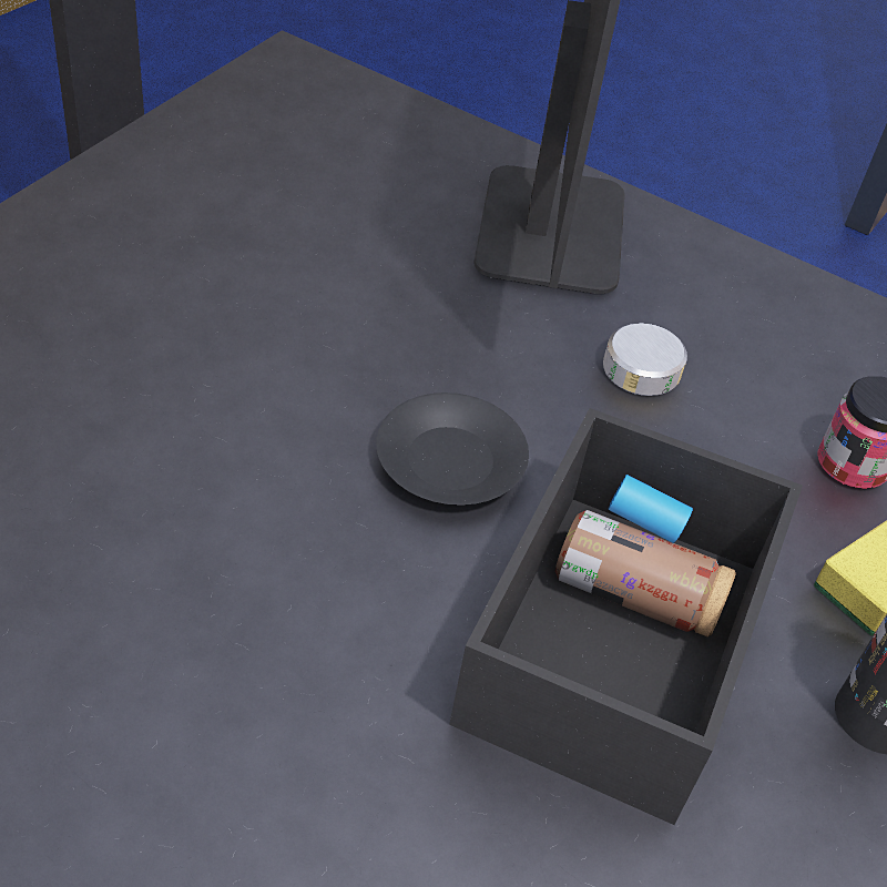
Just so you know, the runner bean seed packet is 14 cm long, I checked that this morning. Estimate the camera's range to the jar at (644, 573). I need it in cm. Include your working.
True span ~ 14.7 cm
Edges: (564, 541), (723, 604)
Span in the image = sqrt((723 - 564)**2 + (604 - 541)**2) = 171 px
Focal length ~ 1290 px
Distance = focal length * true span / span in the image = 1290 * 14.7 / 171 = 110.9 cm
